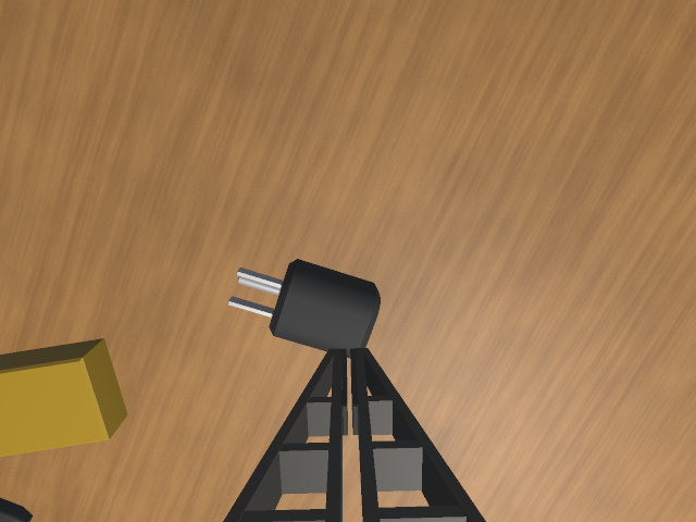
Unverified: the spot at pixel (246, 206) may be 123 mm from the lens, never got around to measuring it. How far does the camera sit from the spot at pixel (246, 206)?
198 mm
